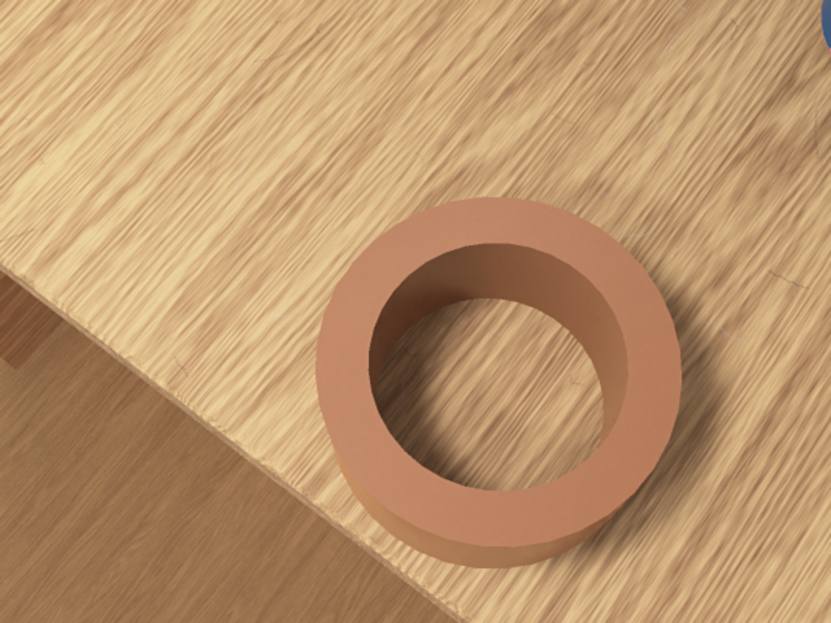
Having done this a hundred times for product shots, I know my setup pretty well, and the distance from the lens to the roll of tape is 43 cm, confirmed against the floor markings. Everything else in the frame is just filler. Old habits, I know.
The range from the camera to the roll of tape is 43 cm.
